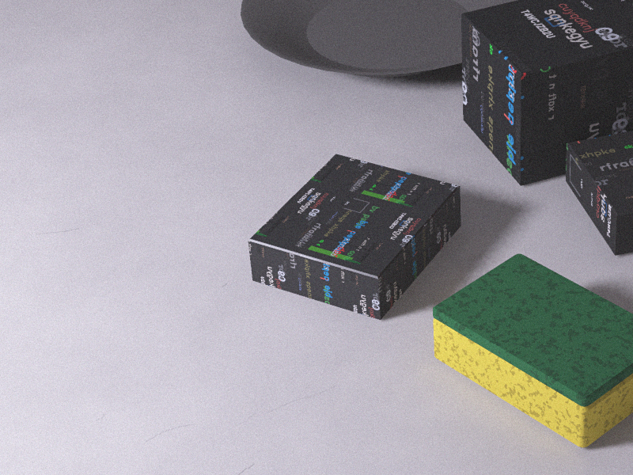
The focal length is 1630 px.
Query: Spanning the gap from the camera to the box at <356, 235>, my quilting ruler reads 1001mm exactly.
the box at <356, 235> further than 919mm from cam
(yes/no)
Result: yes
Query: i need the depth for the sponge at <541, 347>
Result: 895mm
